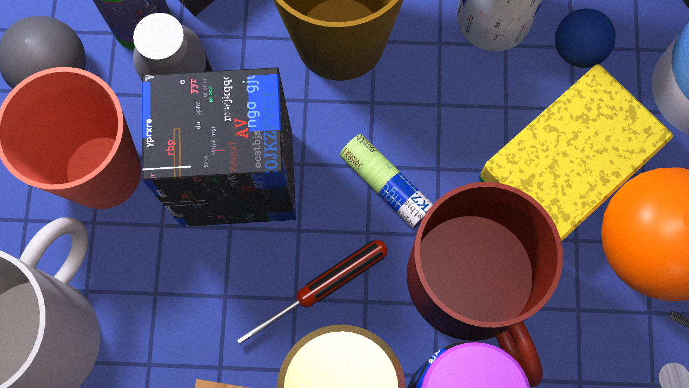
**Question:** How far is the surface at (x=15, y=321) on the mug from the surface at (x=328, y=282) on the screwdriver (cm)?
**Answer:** 20.5 centimeters.

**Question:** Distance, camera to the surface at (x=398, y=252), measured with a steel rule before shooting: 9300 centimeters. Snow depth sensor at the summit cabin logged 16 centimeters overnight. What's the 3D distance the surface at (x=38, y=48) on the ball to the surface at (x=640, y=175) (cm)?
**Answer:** 38.9 centimeters.

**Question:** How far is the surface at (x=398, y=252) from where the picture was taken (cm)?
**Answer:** It looks closer to 59 centimeters, so I'd double-check that 9300 centimeters.

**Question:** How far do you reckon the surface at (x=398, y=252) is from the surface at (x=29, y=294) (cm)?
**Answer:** 24.4 centimeters.

